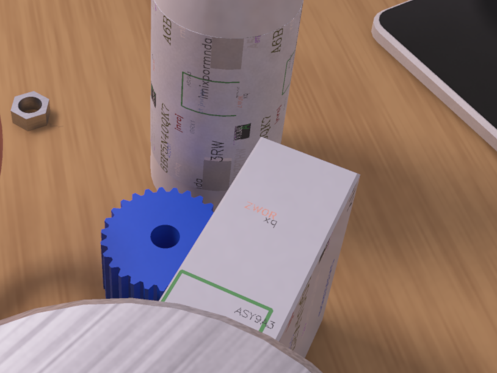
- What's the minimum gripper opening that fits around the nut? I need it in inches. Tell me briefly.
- My estimate is 0.6 inches.
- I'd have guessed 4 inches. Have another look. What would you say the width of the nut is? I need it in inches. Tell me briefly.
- Around 0.6 inches, I'd say.
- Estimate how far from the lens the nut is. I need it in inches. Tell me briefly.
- Somewhere near 13.2 inches.
